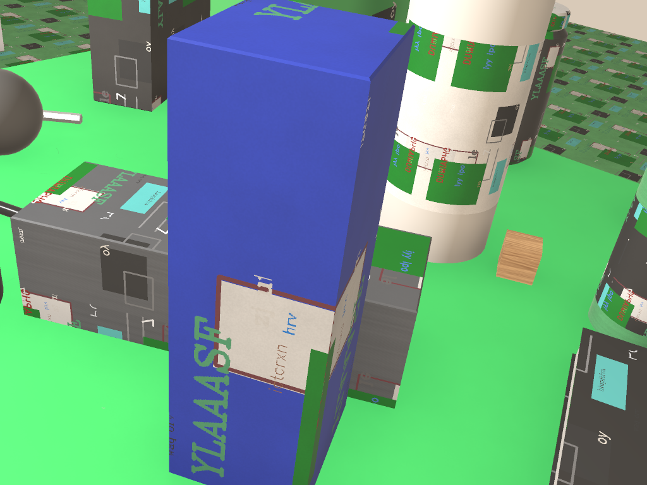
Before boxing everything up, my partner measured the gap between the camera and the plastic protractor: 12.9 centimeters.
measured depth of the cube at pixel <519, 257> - 46.5 centimeters.
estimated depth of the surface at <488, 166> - 44.9 centimeters.
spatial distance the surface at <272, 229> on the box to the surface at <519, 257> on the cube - 28.2 centimeters.
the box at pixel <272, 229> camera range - 22.8 centimeters.
